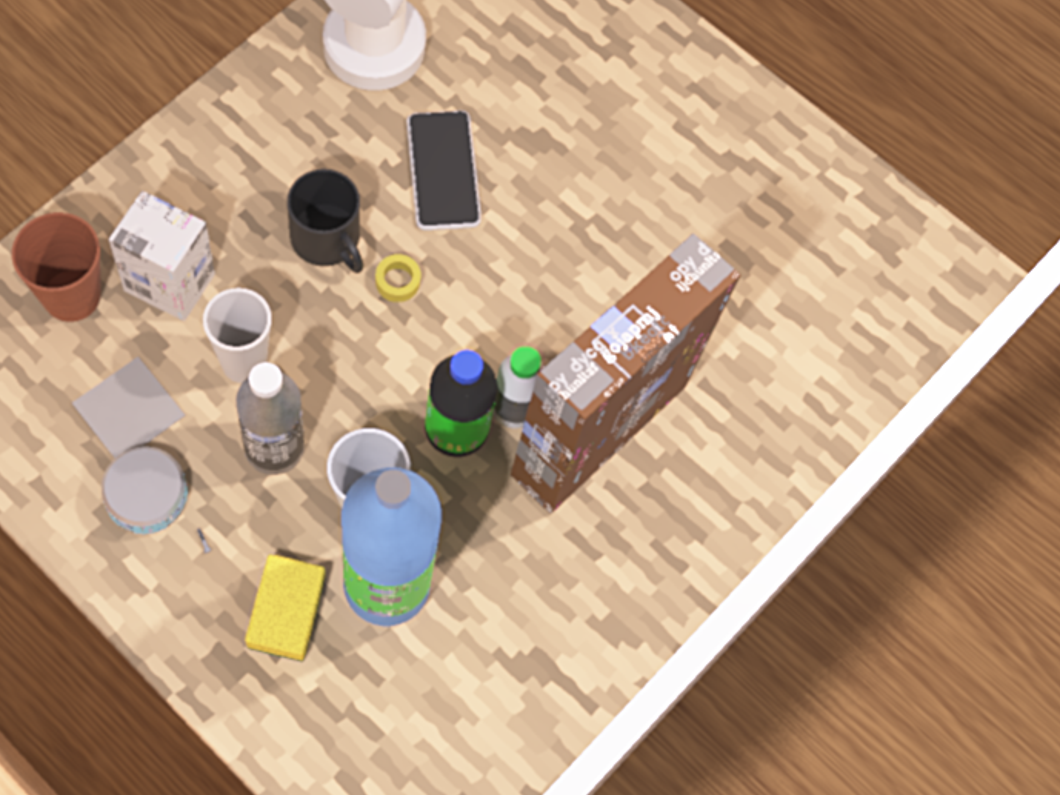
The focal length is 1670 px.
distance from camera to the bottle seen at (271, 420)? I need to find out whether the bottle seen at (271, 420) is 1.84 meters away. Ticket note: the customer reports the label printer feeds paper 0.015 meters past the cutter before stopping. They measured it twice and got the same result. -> About 1.6 meters.
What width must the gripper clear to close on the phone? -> About 0.07 meters.
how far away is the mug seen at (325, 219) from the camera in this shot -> About 1.85 meters.
